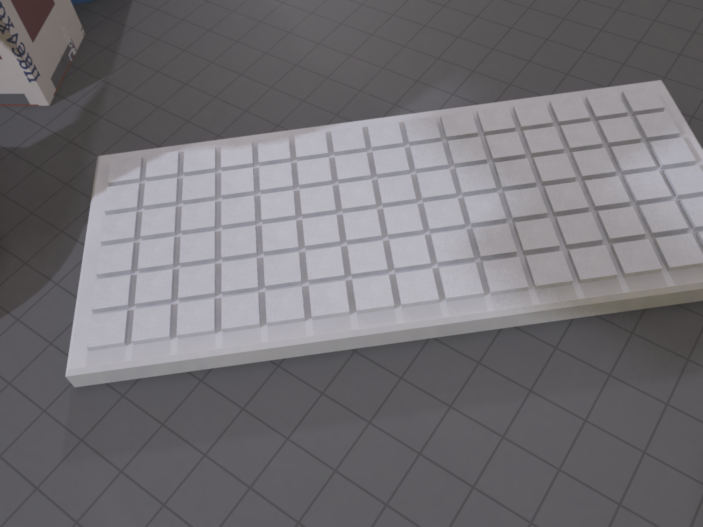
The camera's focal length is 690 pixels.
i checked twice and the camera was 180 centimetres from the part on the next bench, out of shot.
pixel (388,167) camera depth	33.8 centimetres.
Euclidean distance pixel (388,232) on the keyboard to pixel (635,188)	11.6 centimetres.
